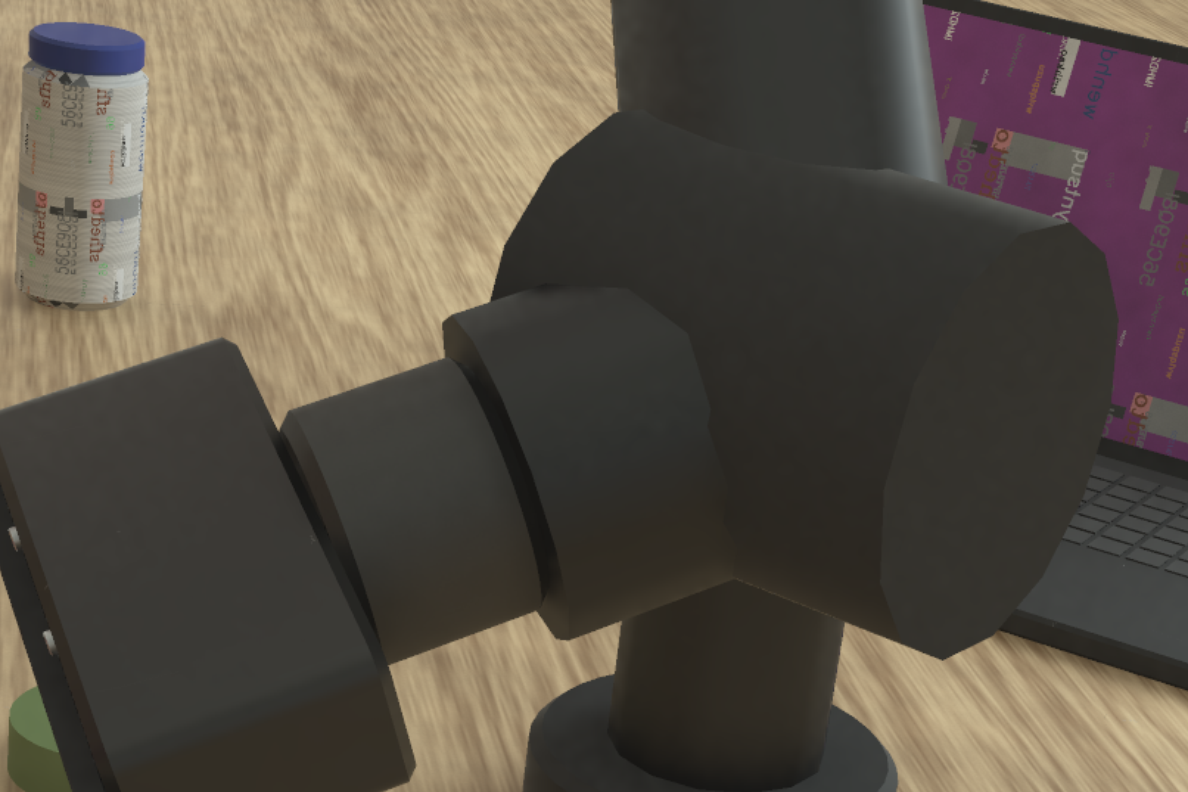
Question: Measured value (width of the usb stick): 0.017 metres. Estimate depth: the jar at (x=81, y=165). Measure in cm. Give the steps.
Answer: Physical span ≈ 5.9 cm
Opposite edges: (20, 164), (143, 169)
Span in the image = √((143 − 20)² + (169 − 164)²) = 123 px
Focal length ≈ 2590 px
Distance from the camera = focal length × physical span ÷ span in the image = 2590 × 5.9 ÷ 123 = 124.2 cm
